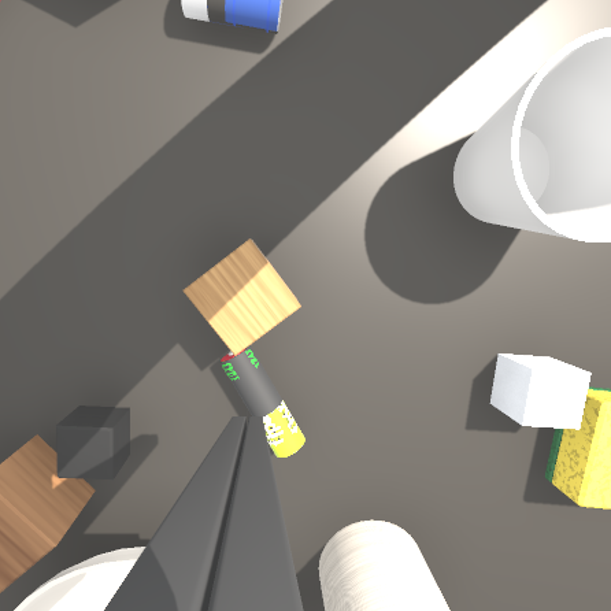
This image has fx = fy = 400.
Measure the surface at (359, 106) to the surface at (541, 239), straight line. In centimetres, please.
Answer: ~13.7 cm.
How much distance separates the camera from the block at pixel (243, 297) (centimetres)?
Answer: ~20.4 cm.
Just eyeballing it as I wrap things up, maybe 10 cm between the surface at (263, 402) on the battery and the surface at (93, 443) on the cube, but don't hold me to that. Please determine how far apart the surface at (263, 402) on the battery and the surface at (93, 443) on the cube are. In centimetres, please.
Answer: ~9.8 cm.
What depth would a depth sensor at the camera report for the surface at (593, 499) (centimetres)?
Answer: ~25.2 cm.
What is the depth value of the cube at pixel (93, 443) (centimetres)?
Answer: ~21.8 cm.
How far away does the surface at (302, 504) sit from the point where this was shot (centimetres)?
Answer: ~27 cm.
